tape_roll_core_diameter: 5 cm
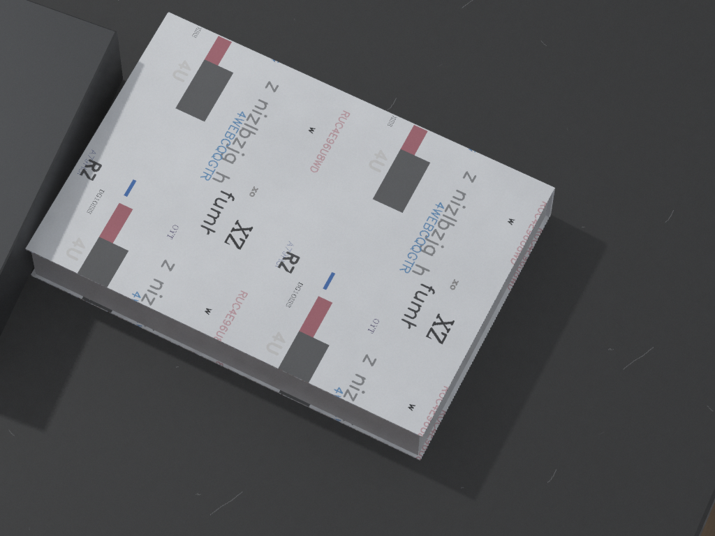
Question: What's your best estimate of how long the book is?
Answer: It's about 22 cm long.

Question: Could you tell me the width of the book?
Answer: Probably around 15 cm.

